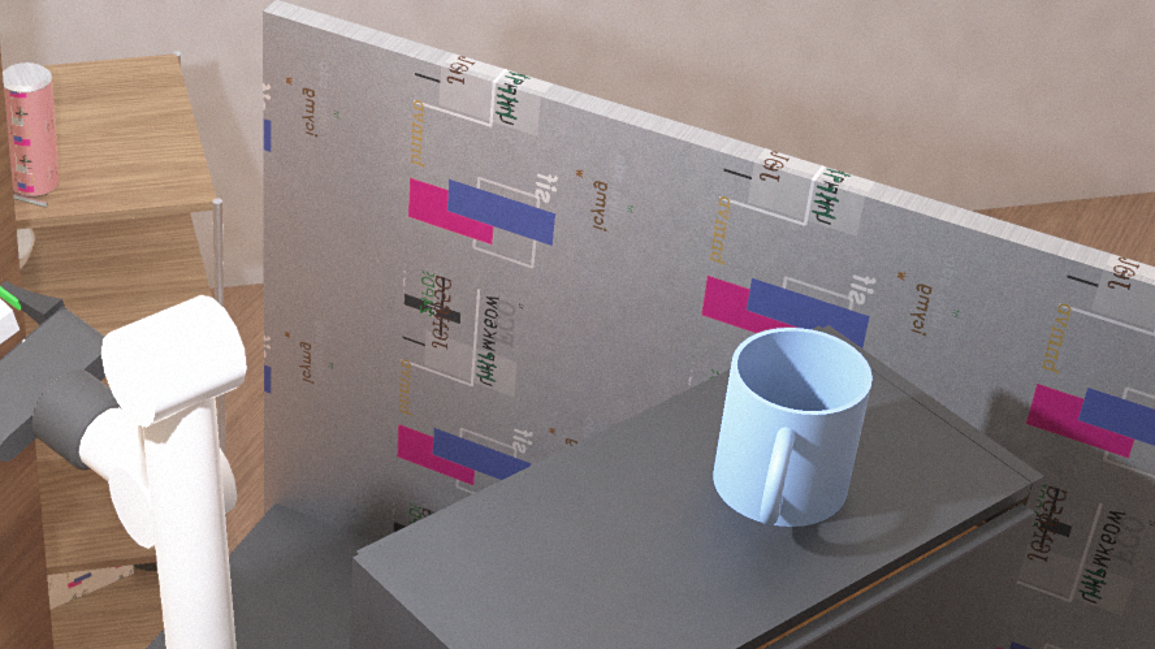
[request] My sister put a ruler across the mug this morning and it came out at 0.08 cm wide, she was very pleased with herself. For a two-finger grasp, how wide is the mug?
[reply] About 0.08 m, going by the photo. Is 0.08 cm a typo?
